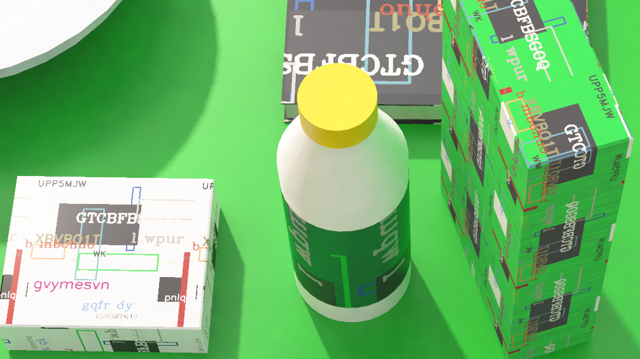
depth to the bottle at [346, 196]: 646 mm
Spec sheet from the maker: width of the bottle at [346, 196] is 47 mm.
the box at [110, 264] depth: 665 mm
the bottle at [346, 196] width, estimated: 47 mm
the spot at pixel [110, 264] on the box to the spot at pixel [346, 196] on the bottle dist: 124 mm
